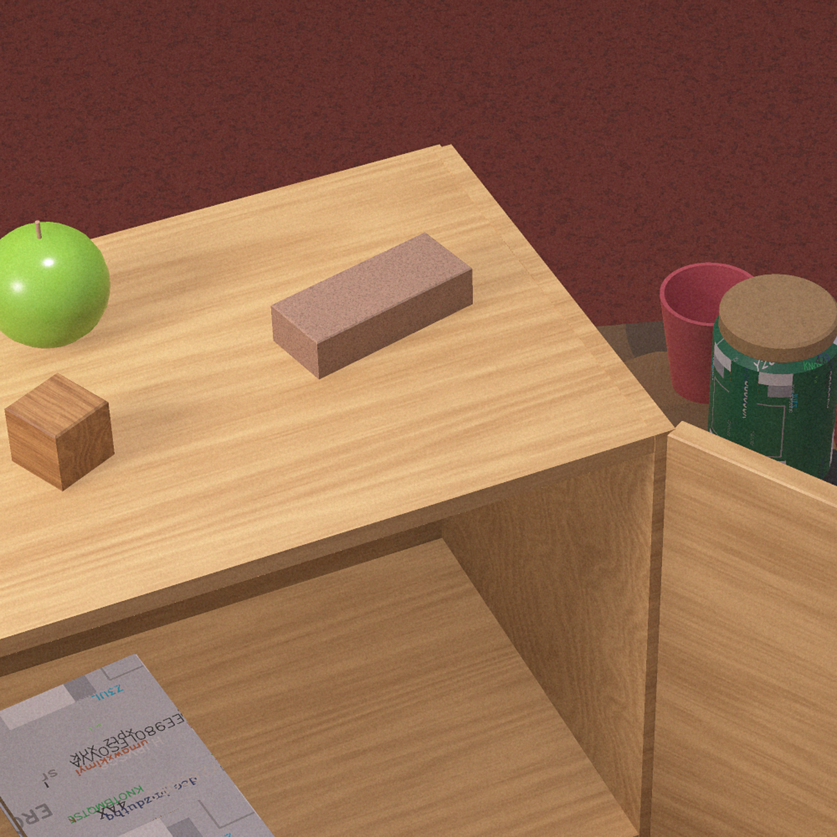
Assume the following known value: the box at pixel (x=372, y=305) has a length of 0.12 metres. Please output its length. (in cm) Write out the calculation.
Real size ≈ 12.0 cm, as given
No estimate is needed, so the answer is 12.0 cm.
